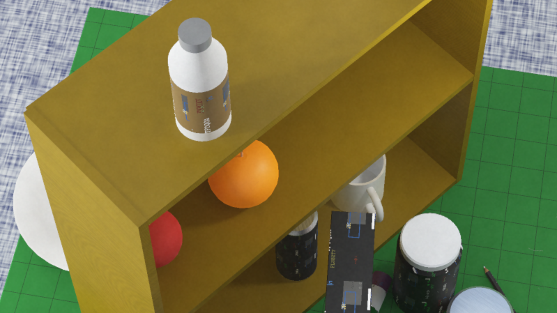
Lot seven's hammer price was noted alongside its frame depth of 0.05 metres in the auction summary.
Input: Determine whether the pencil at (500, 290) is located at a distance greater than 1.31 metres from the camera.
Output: yes
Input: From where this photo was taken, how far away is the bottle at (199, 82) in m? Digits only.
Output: 1.44
